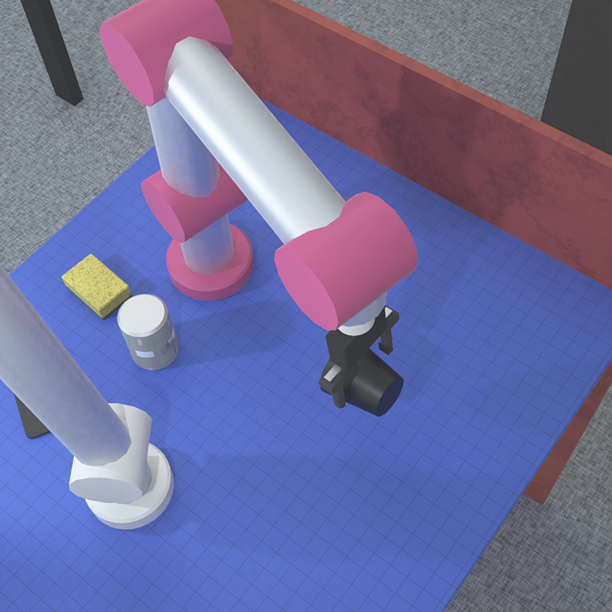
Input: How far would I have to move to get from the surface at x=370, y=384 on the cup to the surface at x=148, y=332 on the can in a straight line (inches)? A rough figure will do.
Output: ~13 in
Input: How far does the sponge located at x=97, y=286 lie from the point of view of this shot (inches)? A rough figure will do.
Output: ~55 in
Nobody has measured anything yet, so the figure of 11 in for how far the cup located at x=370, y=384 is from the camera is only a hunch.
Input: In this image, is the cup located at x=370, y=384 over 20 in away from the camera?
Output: yes
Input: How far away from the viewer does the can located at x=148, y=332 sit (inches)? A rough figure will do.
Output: ~50 in
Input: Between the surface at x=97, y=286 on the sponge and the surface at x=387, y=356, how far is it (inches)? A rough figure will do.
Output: ~19 in
